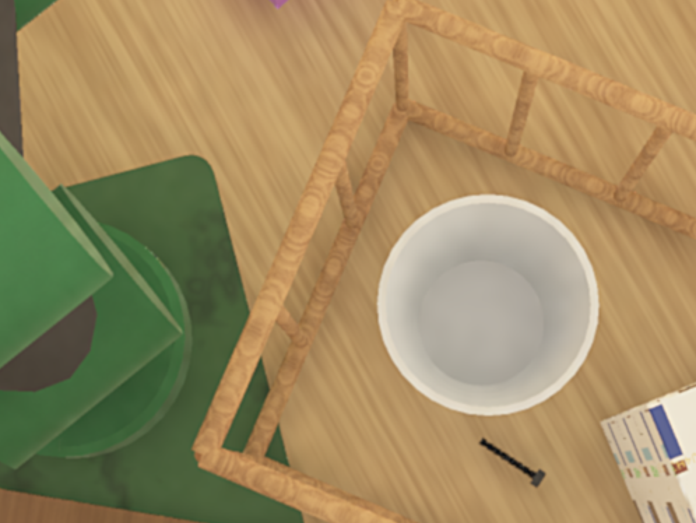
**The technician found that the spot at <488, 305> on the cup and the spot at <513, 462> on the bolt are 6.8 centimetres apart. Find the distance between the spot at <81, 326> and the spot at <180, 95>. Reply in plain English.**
I get 18.7 centimetres.

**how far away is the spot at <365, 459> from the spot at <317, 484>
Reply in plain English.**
It comes to 2.5 centimetres.

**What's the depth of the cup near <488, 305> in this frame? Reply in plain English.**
That's 89 centimetres.

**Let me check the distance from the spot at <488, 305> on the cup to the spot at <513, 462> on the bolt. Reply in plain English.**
According to the information above, 6.8 centimetres.

